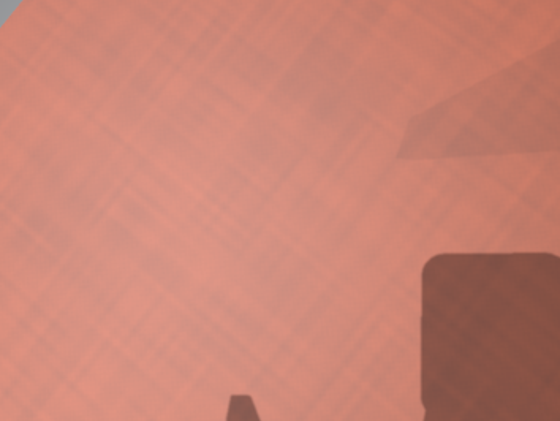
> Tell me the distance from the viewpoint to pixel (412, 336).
0.173 m
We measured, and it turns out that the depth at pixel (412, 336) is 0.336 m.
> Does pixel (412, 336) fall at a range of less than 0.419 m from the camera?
yes
